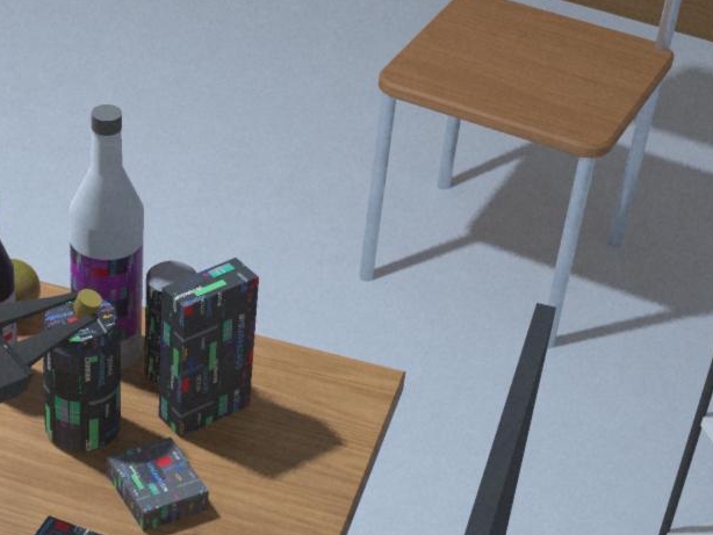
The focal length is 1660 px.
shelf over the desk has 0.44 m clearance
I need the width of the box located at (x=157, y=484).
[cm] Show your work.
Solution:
Depth ≈ 161.0 cm
Edges: (120, 496), (193, 471)
Span in the image = sqrt((193 - 120)^2 + (496 - 471)^2) = 77 px
Real span = depth * span in the image / focal length = 161.0 * 77 / 1660 = 7.5 cm
